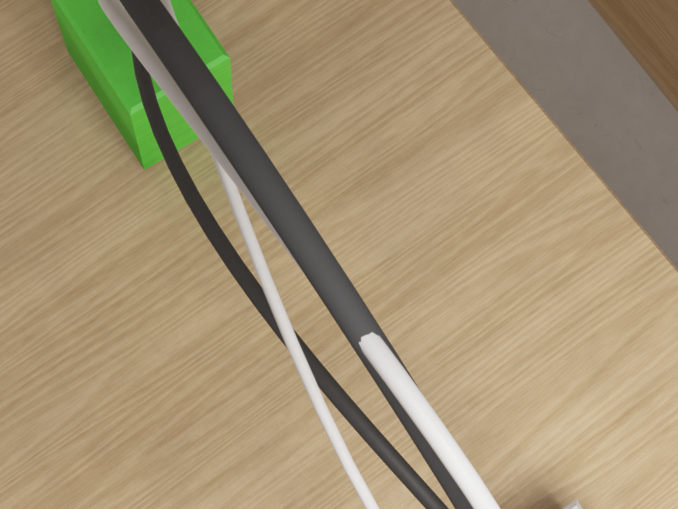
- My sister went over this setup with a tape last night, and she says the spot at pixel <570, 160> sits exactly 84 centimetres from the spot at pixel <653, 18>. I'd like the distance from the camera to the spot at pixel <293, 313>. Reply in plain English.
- 81.4 centimetres from the camera.
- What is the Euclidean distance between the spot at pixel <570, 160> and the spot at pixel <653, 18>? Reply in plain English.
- 84 centimetres, going by the figure you gave.
